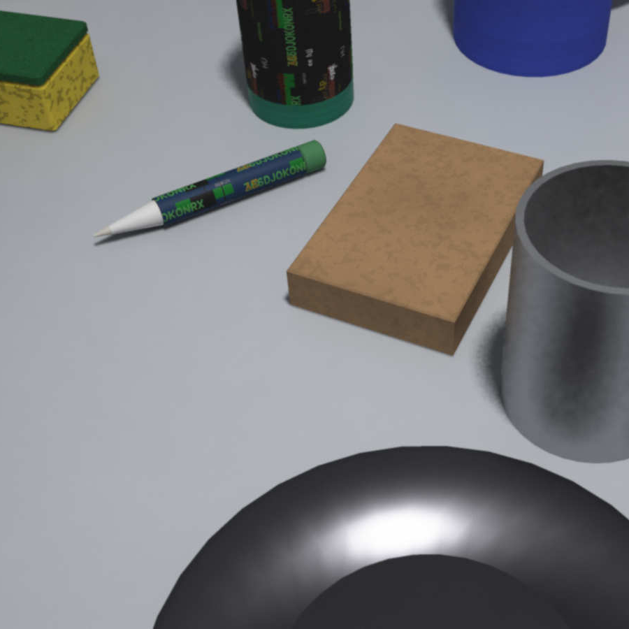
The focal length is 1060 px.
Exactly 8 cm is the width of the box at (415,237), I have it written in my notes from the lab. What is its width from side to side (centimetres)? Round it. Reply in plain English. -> The box at (415,237) has a width of 8 cm.
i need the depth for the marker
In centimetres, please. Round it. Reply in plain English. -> The marker sits 51 cm from the camera.
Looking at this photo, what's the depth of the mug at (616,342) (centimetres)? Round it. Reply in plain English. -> The mug at (616,342) has a depth from the camera of 36 cm.
